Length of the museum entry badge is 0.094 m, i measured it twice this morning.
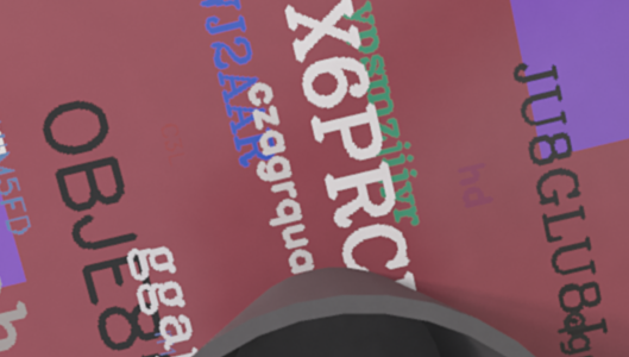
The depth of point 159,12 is 0.206 m.
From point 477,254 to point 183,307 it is 0.075 m.
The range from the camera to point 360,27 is 0.207 m.
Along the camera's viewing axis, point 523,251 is 0.215 m out.
